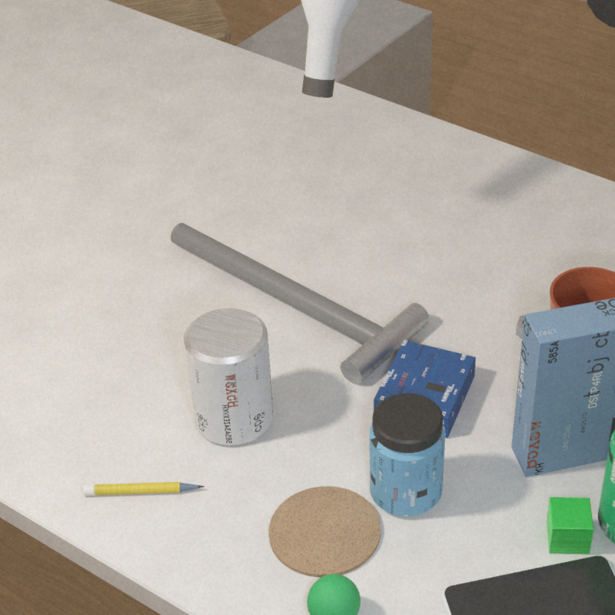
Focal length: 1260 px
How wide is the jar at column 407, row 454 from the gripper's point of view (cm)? About 6.3 centimetres
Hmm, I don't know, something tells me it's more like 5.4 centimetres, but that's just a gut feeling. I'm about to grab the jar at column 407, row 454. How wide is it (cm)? About 6.3 centimetres
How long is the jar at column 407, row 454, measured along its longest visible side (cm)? About 10.8 centimetres
